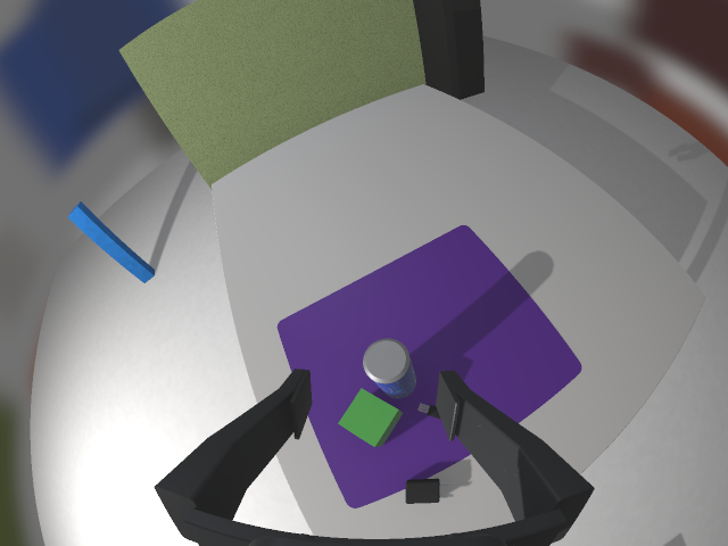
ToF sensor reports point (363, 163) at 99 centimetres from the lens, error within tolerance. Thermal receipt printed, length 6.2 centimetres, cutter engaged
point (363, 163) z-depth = 99 centimetres.
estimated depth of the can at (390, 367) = 41.2 centimetres.
